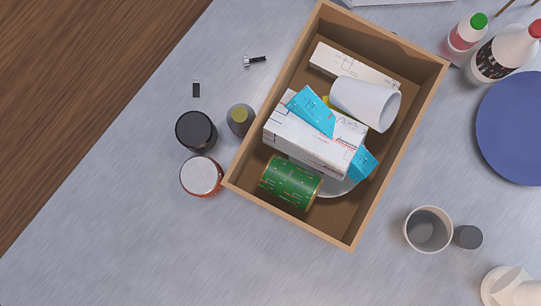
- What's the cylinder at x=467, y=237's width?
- 0.06 m
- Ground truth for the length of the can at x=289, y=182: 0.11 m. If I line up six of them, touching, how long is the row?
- 0.66 m
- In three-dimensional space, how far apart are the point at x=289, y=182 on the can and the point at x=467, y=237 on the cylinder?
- 0.37 m
